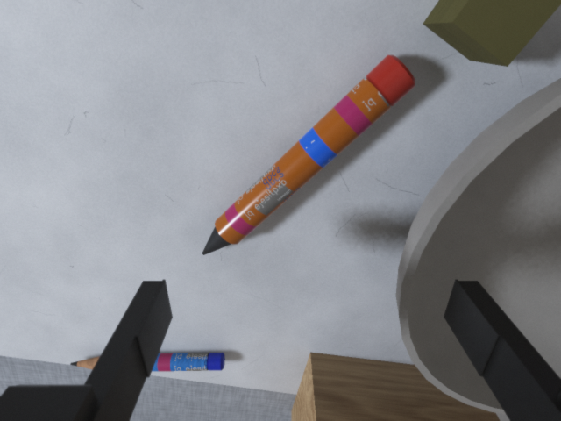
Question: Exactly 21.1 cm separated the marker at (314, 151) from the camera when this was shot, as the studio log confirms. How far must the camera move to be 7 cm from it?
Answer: 14.1 cm

